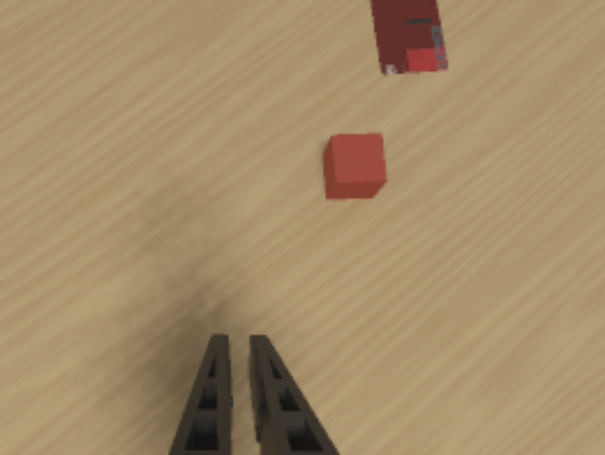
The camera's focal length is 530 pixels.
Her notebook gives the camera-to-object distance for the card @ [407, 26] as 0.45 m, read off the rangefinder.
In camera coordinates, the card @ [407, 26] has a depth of 0.45 m.
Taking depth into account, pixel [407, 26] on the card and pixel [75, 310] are 0.34 m apart.
